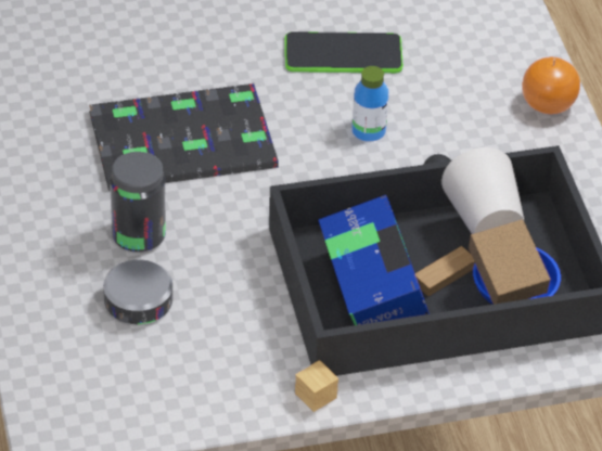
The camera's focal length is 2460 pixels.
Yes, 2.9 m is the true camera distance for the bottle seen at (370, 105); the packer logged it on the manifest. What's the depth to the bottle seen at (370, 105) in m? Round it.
2.9 m
